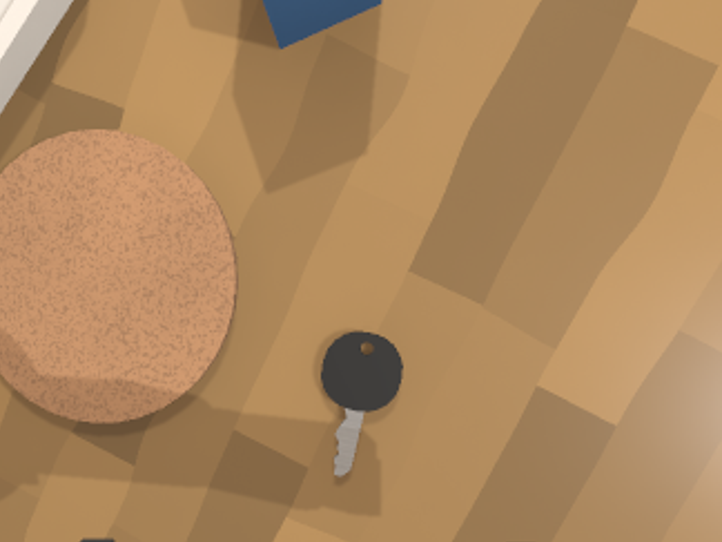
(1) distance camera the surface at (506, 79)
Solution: Approx. 19.4 cm
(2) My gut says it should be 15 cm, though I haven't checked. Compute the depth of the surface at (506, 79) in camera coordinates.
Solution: Approx. 19.4 cm
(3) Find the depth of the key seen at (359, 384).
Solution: Approx. 18.7 cm
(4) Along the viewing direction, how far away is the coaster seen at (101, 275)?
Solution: Approx. 18.9 cm
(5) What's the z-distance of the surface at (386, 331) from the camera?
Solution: Approx. 19.1 cm
